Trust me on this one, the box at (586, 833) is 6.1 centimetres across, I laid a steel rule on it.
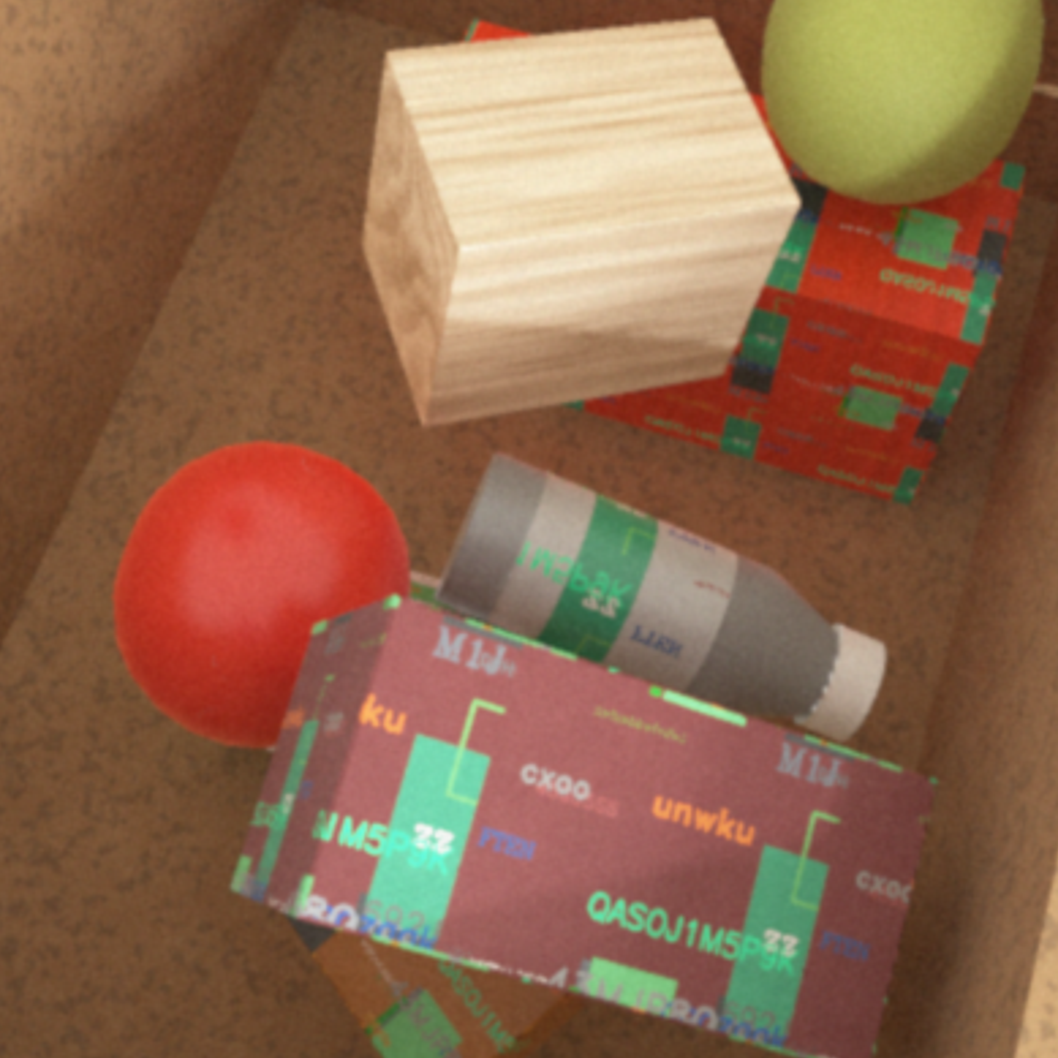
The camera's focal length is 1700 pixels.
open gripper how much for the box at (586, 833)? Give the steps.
Real size = 6.1 cm, as given
There's nothing to calculate: the width is 6.1 cm.
